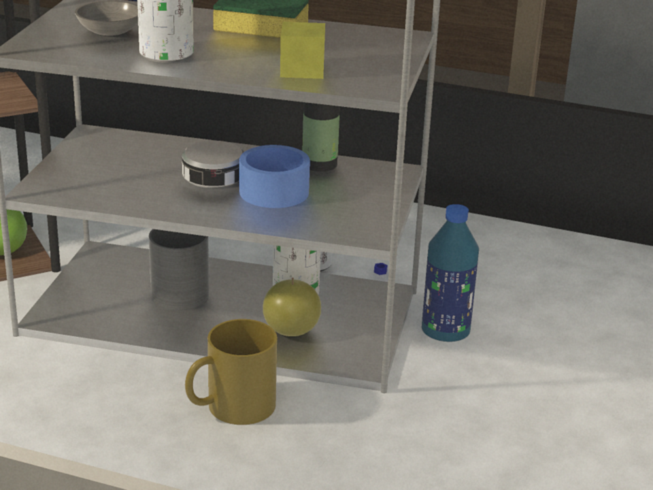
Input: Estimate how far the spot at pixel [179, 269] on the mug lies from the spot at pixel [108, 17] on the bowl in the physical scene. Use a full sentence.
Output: The direct distance between the spot at pixel [108, 17] on the bowl and the spot at pixel [179, 269] on the mug works out to 0.35 m.
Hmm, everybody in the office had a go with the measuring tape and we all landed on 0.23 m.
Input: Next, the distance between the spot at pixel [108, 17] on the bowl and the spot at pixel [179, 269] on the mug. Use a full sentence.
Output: The distance from the spot at pixel [108, 17] on the bowl to the spot at pixel [179, 269] on the mug is 0.23 m.
